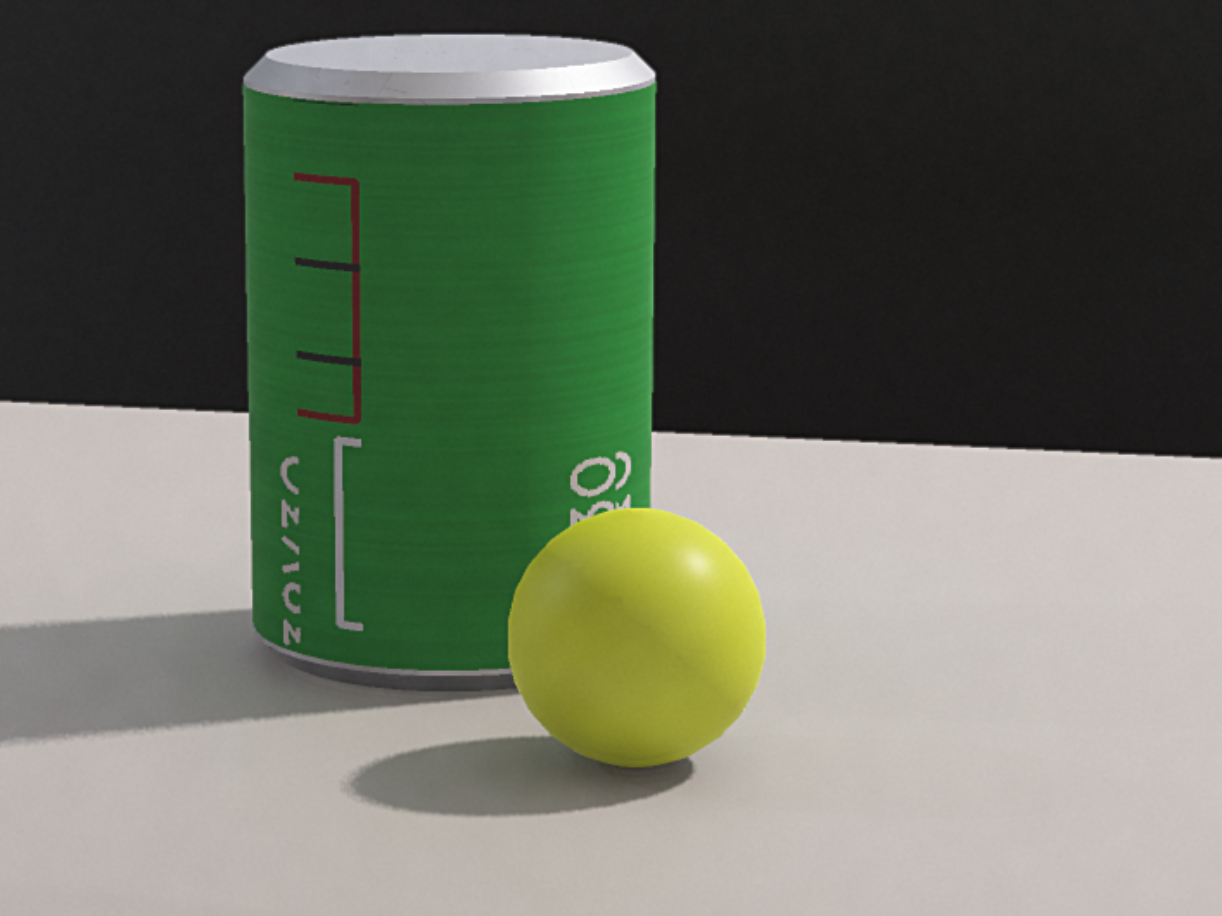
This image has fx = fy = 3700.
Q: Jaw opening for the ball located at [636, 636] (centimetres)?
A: 4.2
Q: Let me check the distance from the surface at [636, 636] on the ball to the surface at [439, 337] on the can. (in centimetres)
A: 7.8
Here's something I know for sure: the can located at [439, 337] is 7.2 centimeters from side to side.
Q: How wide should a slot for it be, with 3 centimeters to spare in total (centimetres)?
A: 10.2
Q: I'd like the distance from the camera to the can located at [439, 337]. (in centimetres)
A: 63.7
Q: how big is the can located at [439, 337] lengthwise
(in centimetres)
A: 12
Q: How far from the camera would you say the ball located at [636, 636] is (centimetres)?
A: 58.8
